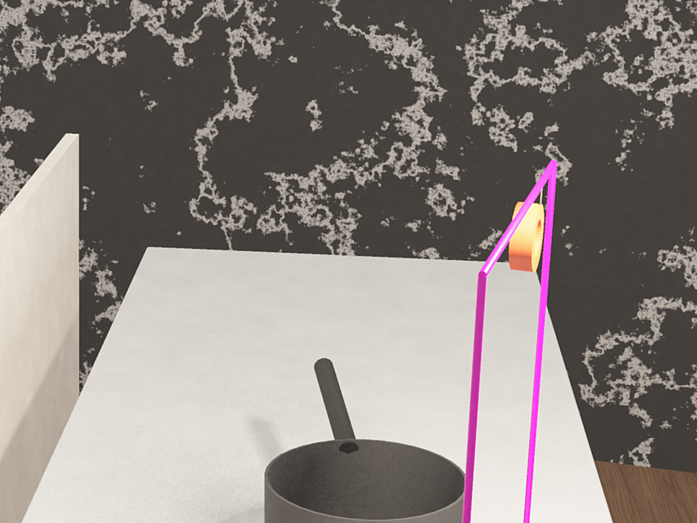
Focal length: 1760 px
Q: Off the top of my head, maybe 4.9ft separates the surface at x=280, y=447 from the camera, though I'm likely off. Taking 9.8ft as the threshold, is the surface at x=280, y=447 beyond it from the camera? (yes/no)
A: no
